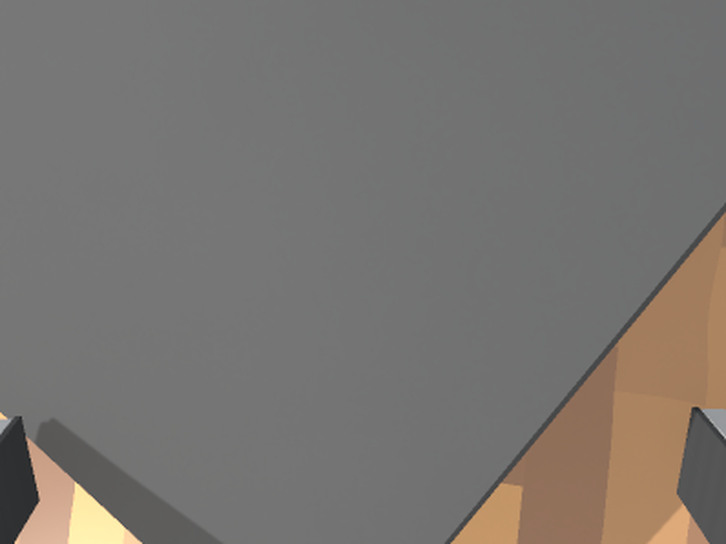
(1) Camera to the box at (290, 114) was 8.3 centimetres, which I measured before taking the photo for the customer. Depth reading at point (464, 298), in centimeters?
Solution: Point (464, 298) is at a depth of 8.2 cm.
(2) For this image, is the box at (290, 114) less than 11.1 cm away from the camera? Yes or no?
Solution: yes
